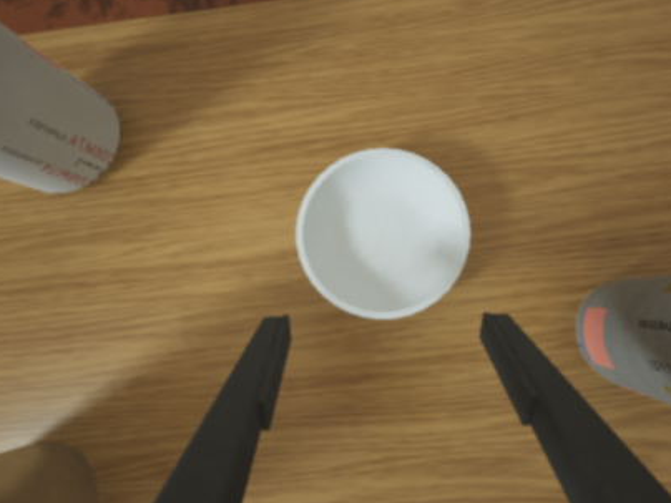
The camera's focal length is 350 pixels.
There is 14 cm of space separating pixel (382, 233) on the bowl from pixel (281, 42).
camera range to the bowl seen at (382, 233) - 20 cm
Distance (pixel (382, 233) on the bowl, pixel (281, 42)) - 14 cm
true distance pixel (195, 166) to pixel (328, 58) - 11 cm
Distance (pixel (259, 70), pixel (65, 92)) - 10 cm
